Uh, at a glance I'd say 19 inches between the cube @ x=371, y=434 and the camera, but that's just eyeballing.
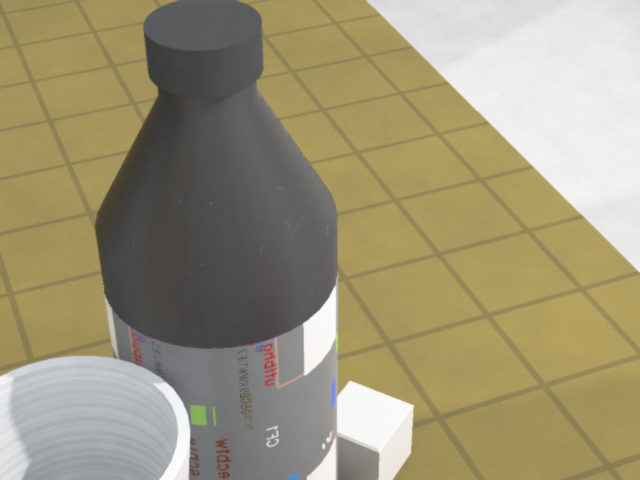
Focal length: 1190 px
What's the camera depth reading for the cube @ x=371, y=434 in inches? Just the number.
16.6
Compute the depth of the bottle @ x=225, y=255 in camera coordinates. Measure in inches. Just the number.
12.2
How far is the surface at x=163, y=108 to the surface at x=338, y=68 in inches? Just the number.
15.4
